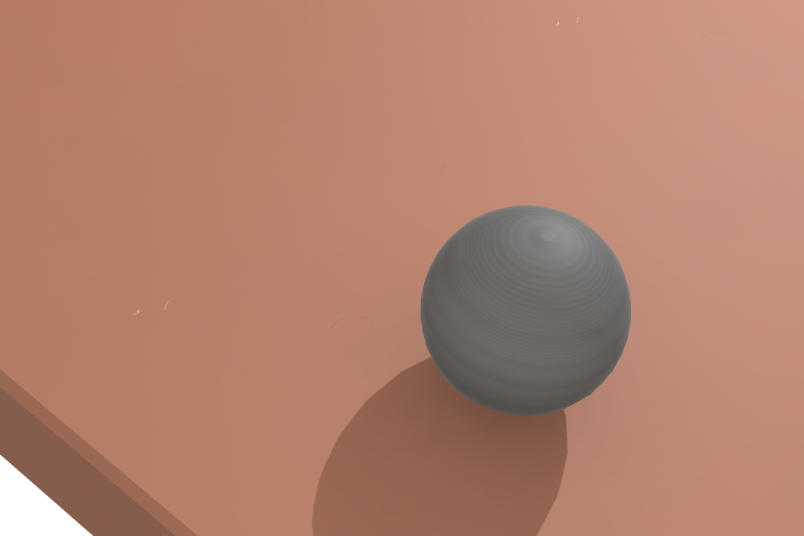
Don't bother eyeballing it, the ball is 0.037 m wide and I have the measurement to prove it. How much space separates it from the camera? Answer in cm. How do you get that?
Physical size = 3.7 cm (from the question)
Endpoints: (451, 236), (599, 385)
Size in pixels = sqrt((599 - 451)**2 + (385 - 236)**2) = 210 px
Focal length ~ 1420 px
Distance from the camera = focal length * physical size / size in pixels = 1420 * 3.7 / 210 = 25.0 cm
